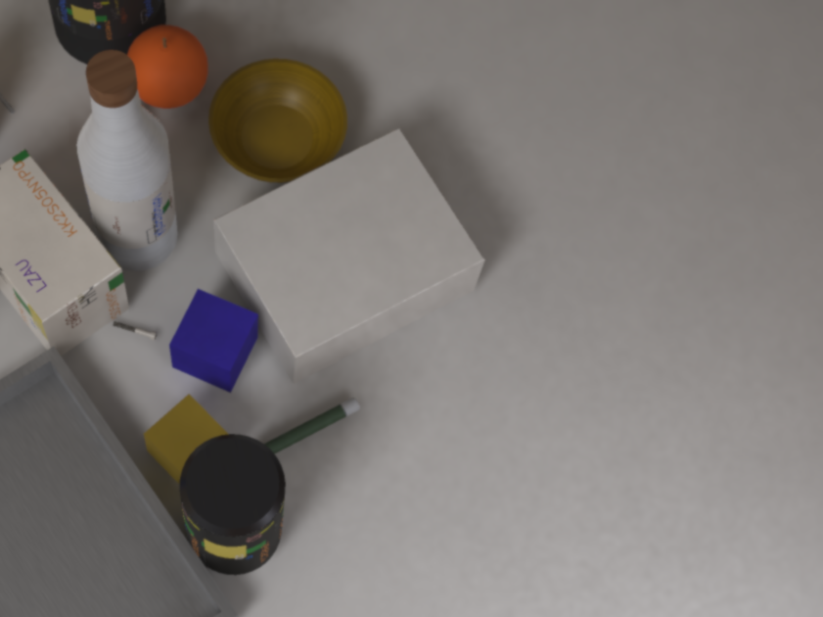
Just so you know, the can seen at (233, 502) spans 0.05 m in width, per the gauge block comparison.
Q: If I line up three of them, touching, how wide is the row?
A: 0.15 m
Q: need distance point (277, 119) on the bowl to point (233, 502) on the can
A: 0.28 m
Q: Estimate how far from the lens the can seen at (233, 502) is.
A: 0.76 m
